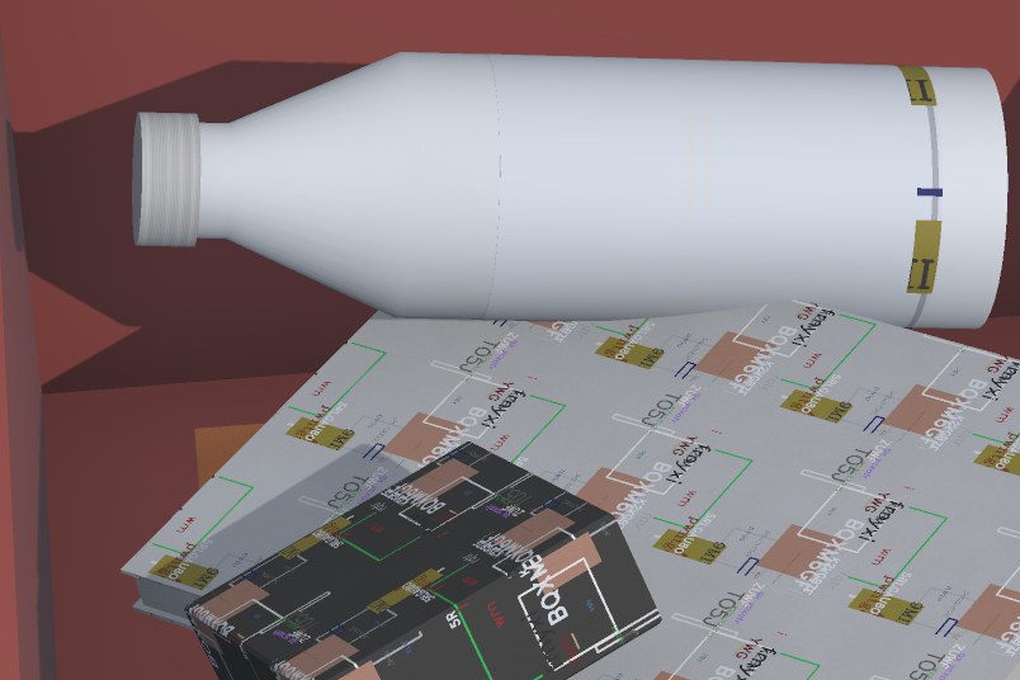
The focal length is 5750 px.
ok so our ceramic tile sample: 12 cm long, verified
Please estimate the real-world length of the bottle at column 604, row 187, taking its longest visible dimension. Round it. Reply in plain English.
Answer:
It comes to about 20 cm.
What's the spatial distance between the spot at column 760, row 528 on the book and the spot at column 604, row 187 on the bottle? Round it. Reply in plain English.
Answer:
It comes to 9 cm.
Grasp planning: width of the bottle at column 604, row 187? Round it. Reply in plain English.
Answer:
About 6 cm.
